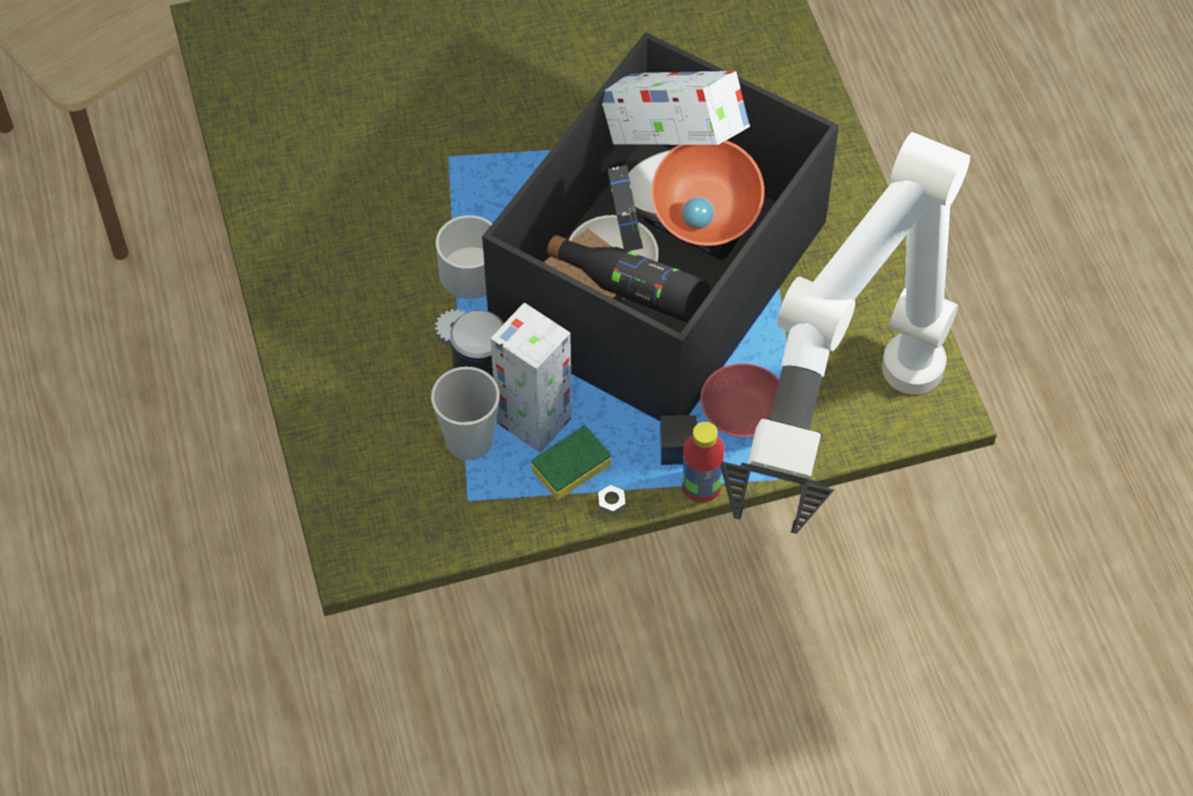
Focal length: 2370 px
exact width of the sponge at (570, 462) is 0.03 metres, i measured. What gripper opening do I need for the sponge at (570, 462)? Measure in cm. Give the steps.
Actual size: about 3.0 cm, as given
No estimate is needed, so the answer is 3.0 cm.
